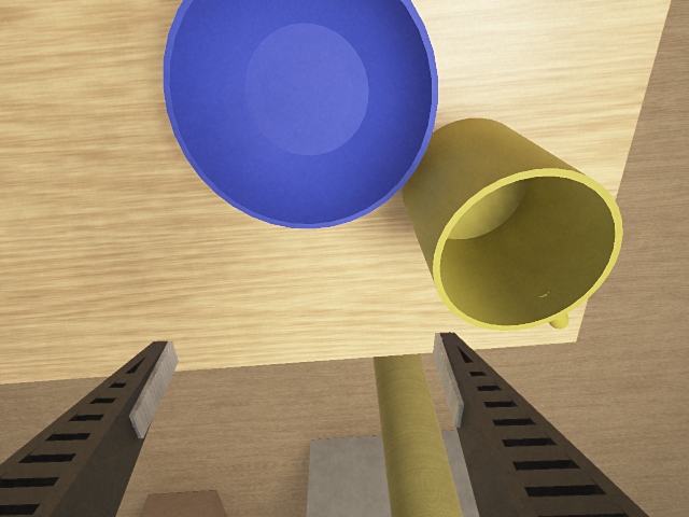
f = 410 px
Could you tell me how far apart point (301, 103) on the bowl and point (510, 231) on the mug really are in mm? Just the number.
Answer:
147
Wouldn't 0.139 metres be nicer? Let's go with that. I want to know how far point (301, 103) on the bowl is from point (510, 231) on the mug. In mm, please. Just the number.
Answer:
147
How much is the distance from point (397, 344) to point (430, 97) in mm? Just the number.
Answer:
194
